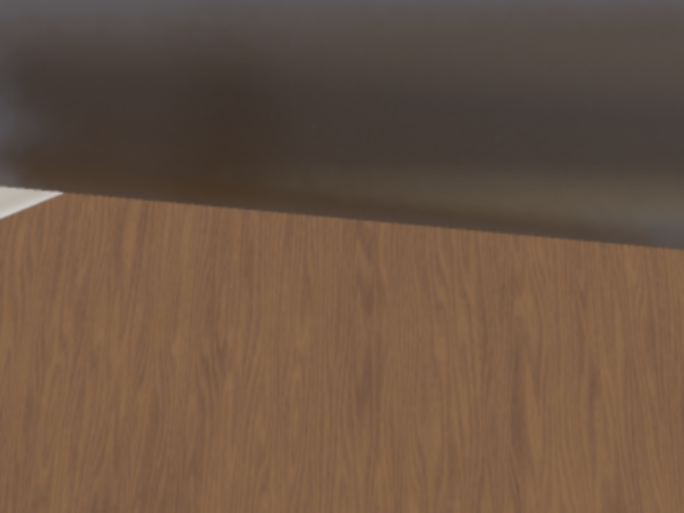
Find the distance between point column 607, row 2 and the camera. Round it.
Depth: 0.58 metres.
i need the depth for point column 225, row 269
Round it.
Roughly 2.44 metres.
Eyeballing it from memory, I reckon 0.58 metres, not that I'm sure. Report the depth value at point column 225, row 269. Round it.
Depth: 2.44 metres.
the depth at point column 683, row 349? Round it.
It's about 2.37 metres away.
